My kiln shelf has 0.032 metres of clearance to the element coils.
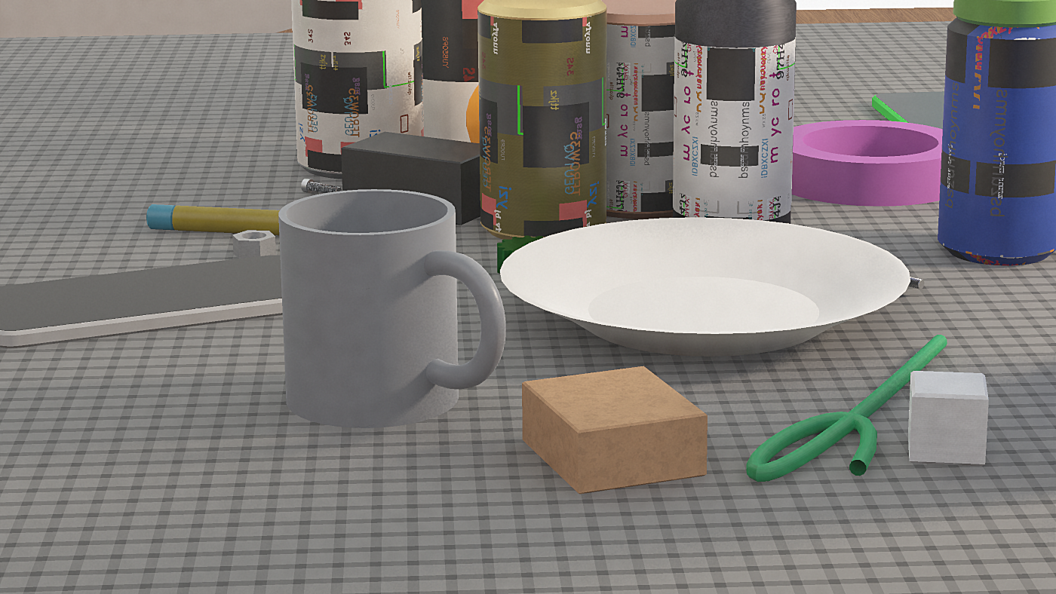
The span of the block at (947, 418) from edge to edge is 0.029 metres.
